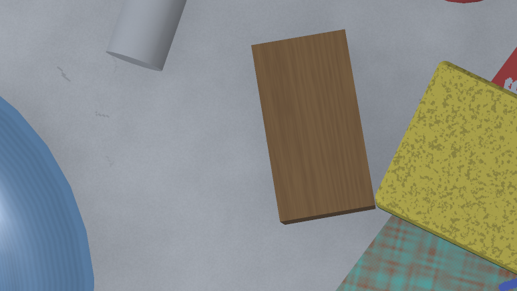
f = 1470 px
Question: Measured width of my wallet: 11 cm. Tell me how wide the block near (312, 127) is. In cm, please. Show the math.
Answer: Depth ≈ 59.9 cm
Edge pixels: (265, 135), (360, 119)
Size in the image = √((360 − 265)² + (135 − 119)²) = 96 px
Actual size = depth × size in the image ÷ focal length = 59.9 × 96 ÷ 1470 = 3.9 cm
